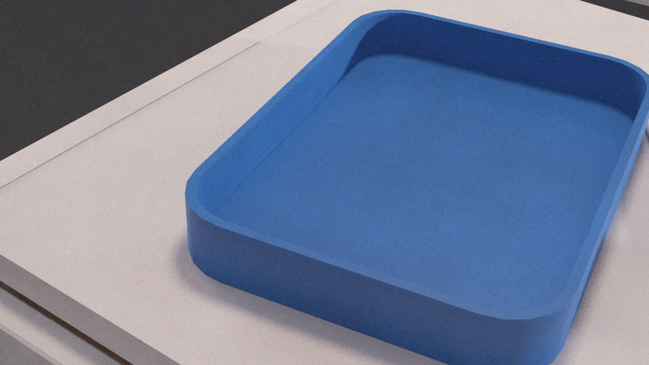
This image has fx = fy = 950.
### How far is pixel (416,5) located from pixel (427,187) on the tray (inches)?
5.9

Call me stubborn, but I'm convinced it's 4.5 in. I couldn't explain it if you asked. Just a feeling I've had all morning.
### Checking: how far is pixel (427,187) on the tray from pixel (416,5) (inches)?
5.9

